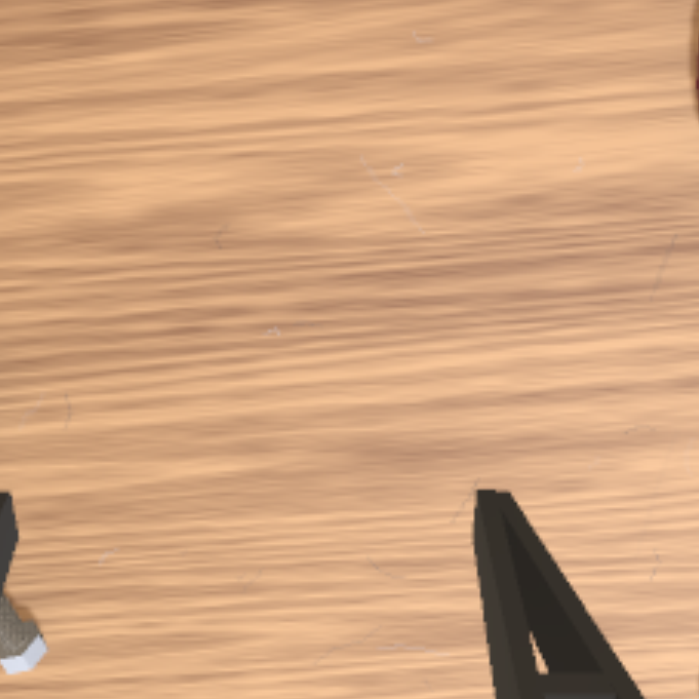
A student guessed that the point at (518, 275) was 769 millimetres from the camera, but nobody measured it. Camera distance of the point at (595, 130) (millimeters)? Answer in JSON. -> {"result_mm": 170}
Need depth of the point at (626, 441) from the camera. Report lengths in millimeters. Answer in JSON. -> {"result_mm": 209}
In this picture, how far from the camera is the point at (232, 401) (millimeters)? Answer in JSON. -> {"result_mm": 202}
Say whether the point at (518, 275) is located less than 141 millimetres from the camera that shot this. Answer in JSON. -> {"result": false}
